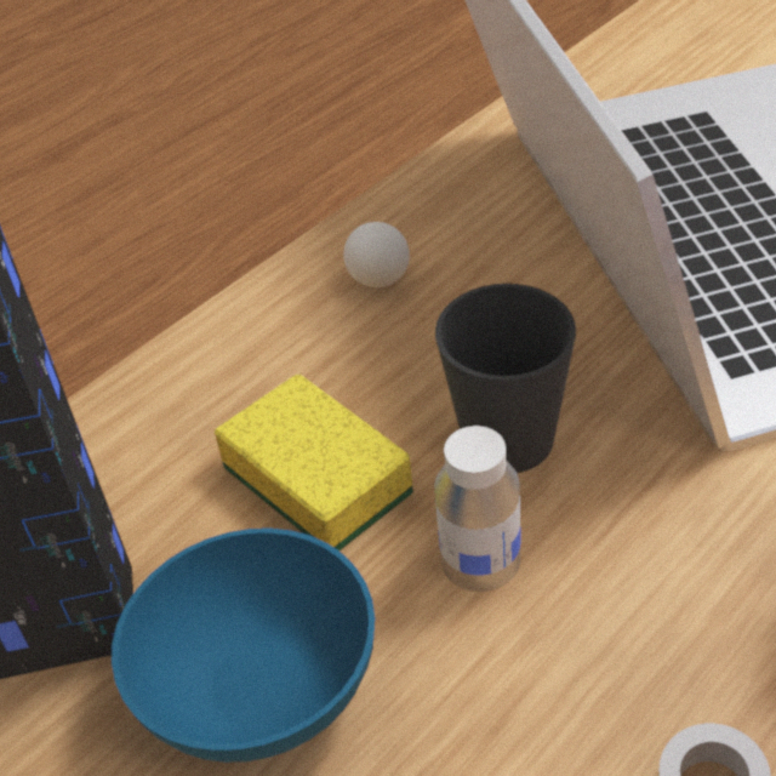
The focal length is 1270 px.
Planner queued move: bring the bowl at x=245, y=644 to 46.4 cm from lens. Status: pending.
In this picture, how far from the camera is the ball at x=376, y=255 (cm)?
81.4
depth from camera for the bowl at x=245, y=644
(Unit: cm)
64.7
